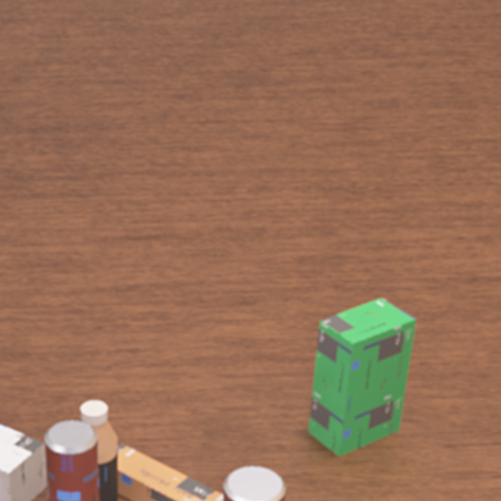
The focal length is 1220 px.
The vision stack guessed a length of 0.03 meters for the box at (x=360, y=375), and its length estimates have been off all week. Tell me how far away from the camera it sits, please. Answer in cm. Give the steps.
True size ≈ 19.0 cm
Edge pixels: (347, 452), (370, 303)
Size in pixels = √((370 - 347)² + (452 - 303)²) = 151 px
Distance = focal length × true size / size in pixels = 1220 × 19.0 / 151 = 153.5 cm
